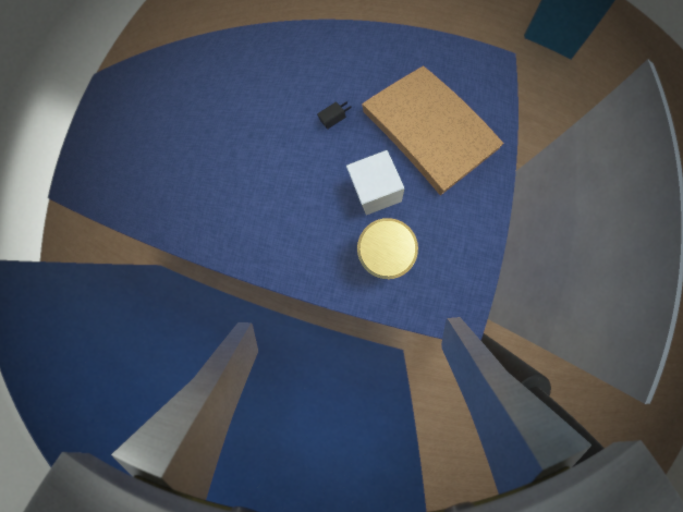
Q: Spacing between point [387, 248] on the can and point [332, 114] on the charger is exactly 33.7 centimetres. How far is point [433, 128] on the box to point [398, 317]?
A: roughly 39.8 centimetres
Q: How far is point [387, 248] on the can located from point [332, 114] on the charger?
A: 33.7 centimetres
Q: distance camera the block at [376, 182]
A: roughly 44.7 centimetres
